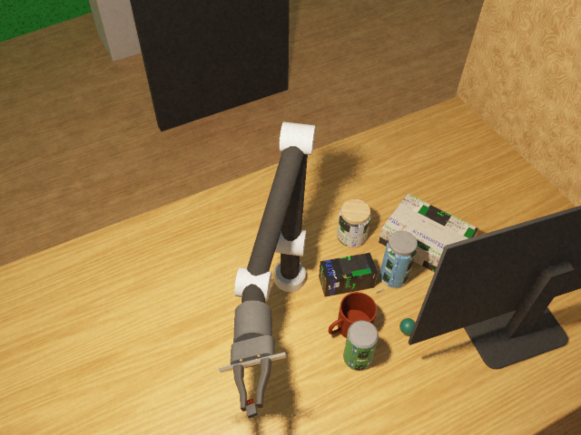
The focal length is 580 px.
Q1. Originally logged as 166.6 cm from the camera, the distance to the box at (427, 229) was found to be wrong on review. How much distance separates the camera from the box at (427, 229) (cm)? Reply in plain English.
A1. It's 149.2 cm away.

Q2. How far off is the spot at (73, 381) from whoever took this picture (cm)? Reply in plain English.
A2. The depth is 129.7 cm.

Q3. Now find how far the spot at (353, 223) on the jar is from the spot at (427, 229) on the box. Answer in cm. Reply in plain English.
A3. Roughly 19.7 cm in a straight line.

